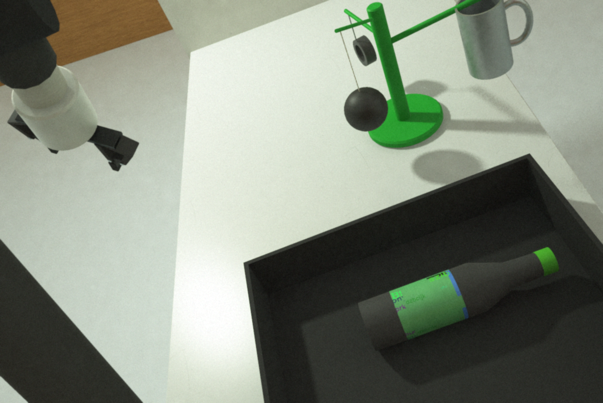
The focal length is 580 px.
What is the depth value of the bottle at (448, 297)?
Approx. 0.662 m
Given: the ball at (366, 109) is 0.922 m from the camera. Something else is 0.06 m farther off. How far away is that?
0.982 m
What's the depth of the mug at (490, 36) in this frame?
Approx. 0.887 m
